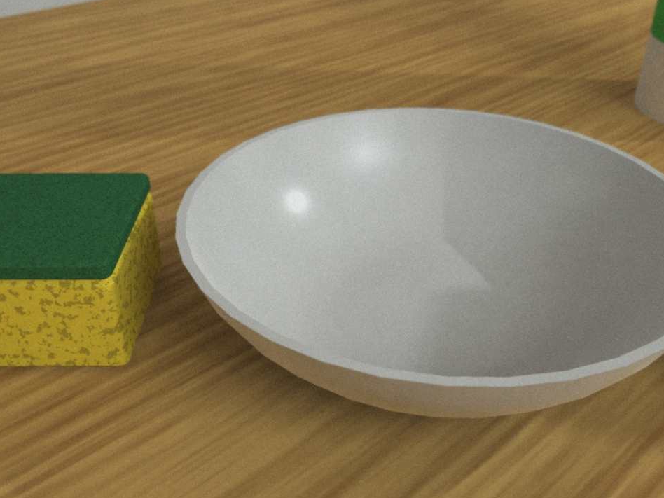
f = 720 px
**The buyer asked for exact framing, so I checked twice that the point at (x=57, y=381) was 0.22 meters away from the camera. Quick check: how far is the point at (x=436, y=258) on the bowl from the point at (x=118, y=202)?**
0.116 meters

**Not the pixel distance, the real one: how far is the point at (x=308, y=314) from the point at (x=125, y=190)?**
0.074 meters

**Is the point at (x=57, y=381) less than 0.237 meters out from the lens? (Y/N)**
Y

